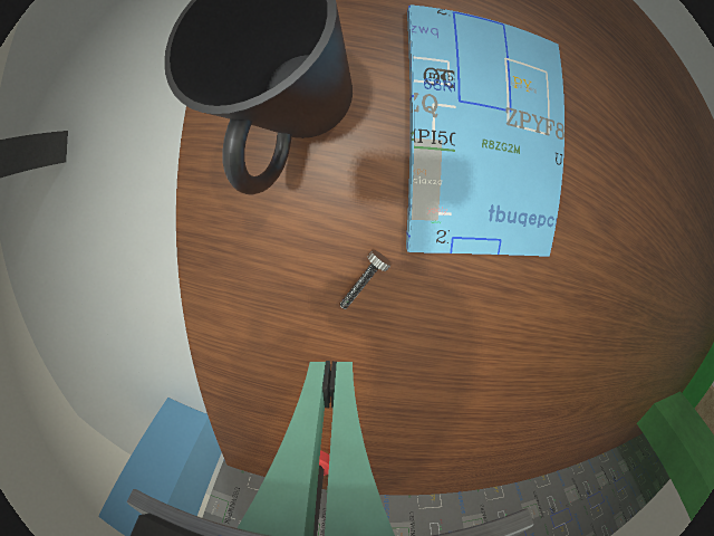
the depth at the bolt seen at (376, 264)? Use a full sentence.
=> The distance between the lens and the bolt seen at (376, 264) is 19cm.
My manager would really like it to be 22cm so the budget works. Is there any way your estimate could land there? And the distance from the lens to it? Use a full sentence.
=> Relative to the camera, the bolt seen at (376, 264) sits at a depth of 19cm.
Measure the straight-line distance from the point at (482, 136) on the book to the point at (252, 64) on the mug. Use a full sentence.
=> The distance from the point at (482, 136) on the book to the point at (252, 64) on the mug is 17cm.
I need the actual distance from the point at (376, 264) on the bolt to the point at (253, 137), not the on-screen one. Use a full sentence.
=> The direct distance between the point at (376, 264) on the bolt and the point at (253, 137) works out to 14cm.
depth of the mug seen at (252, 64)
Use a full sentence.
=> The mug seen at (252, 64) has a depth from the camera of 12cm.
